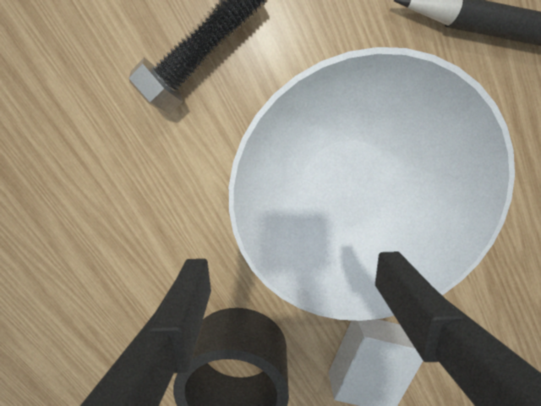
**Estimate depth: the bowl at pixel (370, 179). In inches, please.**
8.1

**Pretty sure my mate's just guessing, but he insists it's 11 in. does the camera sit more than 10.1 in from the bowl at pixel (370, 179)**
no

